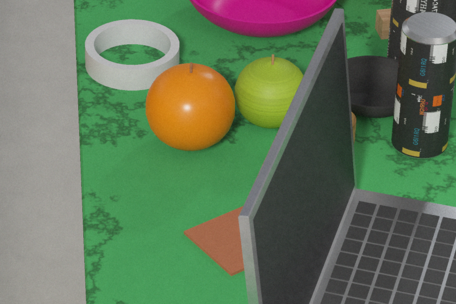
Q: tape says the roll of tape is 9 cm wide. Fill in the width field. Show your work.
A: Physical size = 9.0 cm (from the question)
So the width is 9.0 cm.
